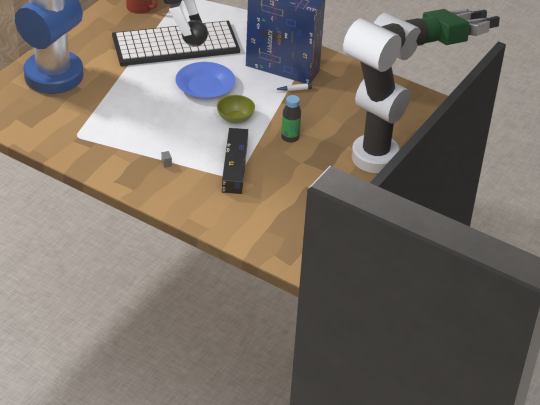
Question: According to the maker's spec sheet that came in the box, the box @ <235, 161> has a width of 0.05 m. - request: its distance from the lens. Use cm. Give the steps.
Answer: Actual size = 5.0 cm (given)
Edge pixels: (224, 159), (245, 162)
Size in the image = √((245 − 224)² + (162 − 159)²) = 21 px
Focal length ≈ 1300 px
Distance from the camera = focal length × actual size ÷ size in the image = 1300 × 5.0 ÷ 21 = 309.5 cm
